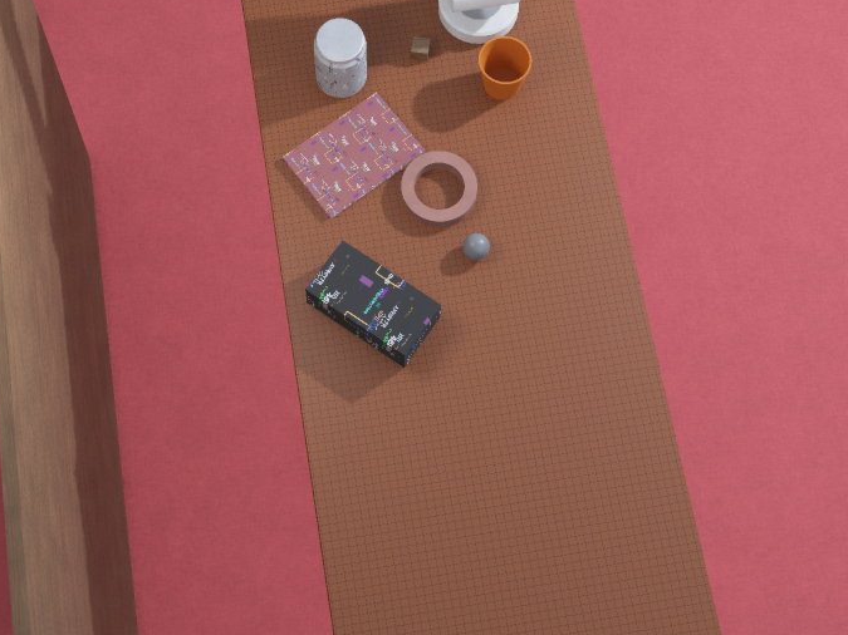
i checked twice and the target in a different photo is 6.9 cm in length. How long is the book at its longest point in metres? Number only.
0.18
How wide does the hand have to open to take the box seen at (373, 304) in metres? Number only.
0.1
